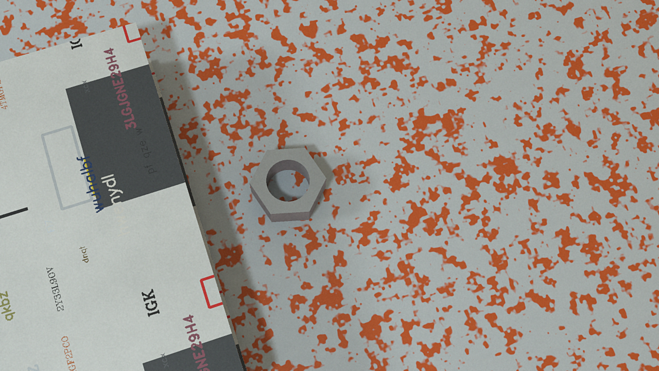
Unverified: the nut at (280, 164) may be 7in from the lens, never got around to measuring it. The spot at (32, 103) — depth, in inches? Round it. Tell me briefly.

I'd say 13in.

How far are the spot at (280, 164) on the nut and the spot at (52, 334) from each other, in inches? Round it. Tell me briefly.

Roughly 4in.

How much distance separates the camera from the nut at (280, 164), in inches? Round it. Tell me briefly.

Looks like 14in.

